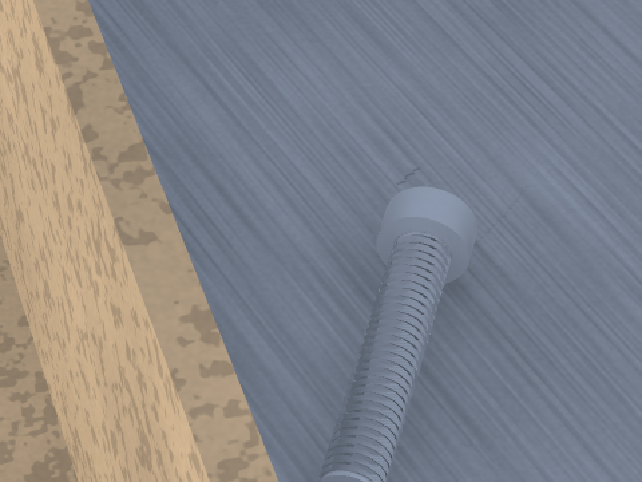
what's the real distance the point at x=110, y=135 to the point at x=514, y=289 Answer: 10.2 cm
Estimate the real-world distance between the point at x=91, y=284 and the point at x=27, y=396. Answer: 6 cm
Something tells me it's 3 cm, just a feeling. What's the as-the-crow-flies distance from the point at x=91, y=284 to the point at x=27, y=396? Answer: 6 cm
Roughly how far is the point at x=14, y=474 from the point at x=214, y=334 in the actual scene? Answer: 8.6 cm
